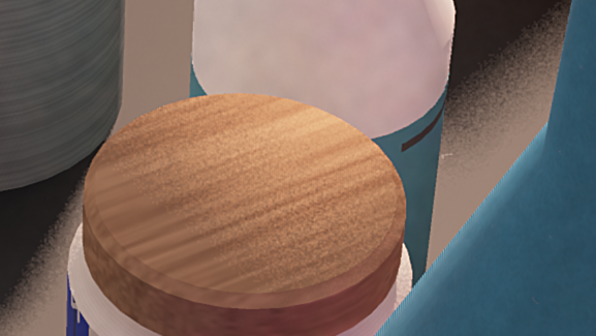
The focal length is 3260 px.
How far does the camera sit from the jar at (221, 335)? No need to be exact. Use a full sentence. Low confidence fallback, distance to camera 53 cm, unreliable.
Measured from the camera, the jar at (221, 335) is 59 cm away.
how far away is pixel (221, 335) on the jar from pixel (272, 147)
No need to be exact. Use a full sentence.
A string stretched from pixel (221, 335) on the jar to pixel (272, 147) would measure 4 cm.
